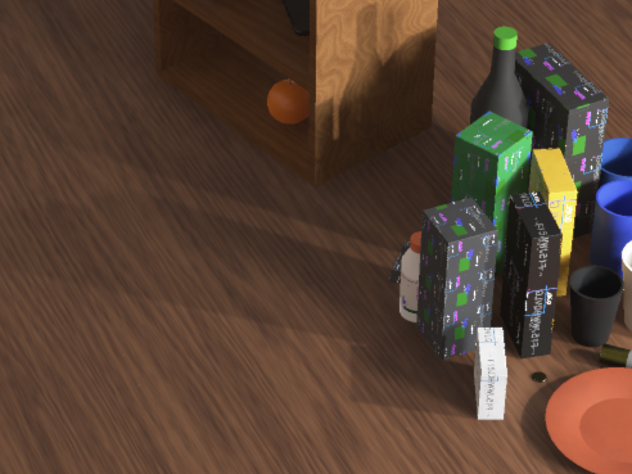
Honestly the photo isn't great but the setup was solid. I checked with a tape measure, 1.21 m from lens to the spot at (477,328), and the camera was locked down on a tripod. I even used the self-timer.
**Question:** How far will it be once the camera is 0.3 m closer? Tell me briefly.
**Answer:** That comes to 0.91 m.

